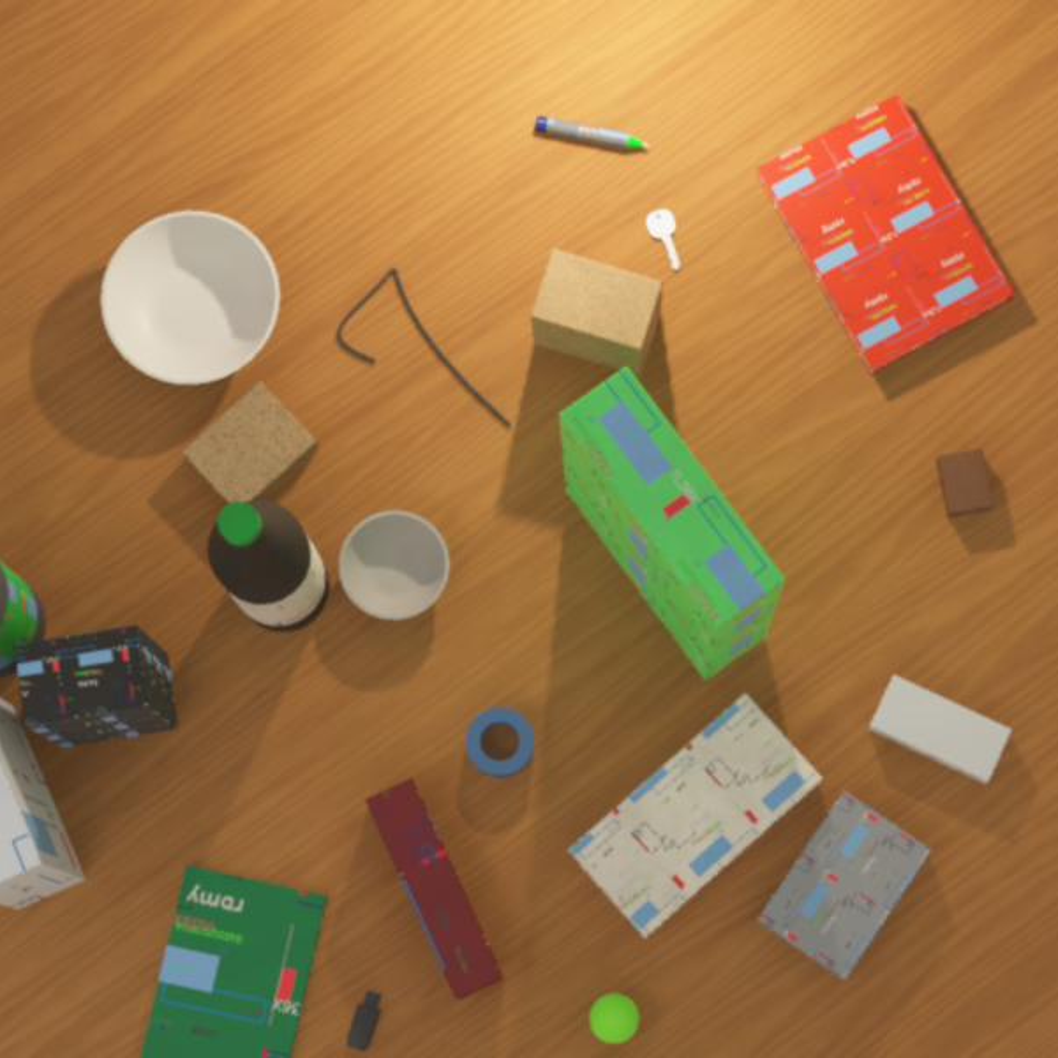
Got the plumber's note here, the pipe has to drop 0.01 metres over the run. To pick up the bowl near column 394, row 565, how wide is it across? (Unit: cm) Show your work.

Distance ~ 247.2 cm
Endpoints: (339, 565), (448, 565)
Apparent span = 448 - 339 = 109 px
Focal length ~ 3010 px
True span = distance * apparent span / focal length = 247.2 * 109 / 3010 = 9.0 cm
